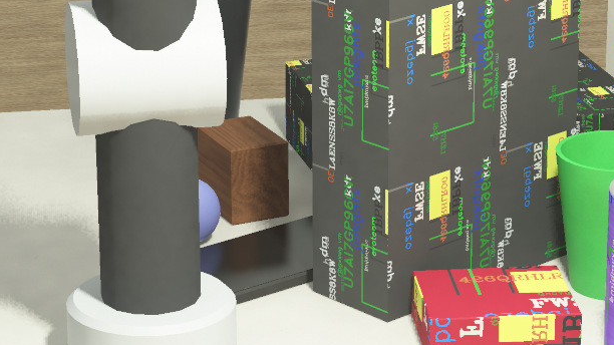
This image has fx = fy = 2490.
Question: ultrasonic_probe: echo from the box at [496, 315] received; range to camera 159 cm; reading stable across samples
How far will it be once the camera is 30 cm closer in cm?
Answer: 129 cm

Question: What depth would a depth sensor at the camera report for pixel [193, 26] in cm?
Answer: 152 cm

